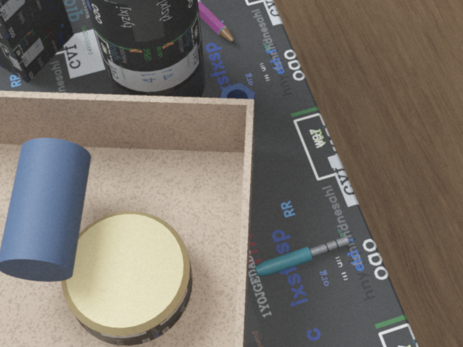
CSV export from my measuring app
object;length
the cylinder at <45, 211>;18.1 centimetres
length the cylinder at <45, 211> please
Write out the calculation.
Physical size ~ 18.1 cm (your figure)
There's nothing to calculate: the length is 18.1 cm.
